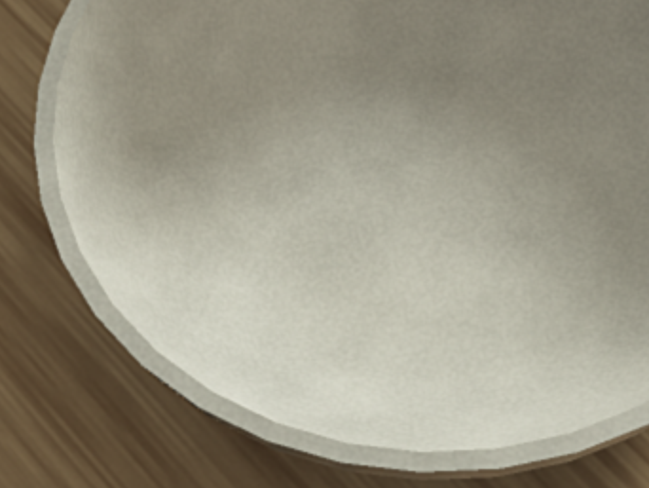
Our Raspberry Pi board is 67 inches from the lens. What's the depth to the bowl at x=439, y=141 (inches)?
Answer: about 12 inches
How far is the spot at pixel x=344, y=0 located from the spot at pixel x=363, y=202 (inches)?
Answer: about 1.6 inches
